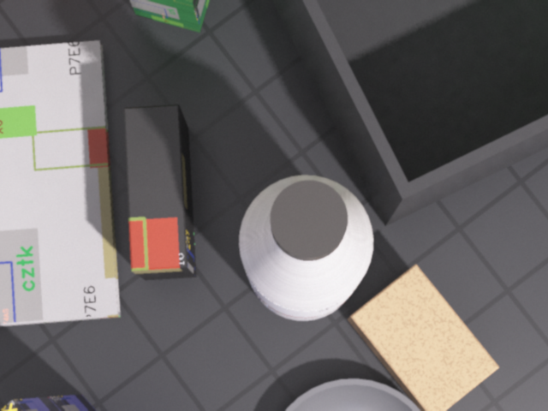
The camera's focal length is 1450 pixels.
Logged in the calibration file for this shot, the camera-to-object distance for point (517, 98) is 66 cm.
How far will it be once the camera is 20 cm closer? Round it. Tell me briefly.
That would be 46 cm.
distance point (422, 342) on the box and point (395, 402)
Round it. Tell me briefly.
Straight line: 3 cm.
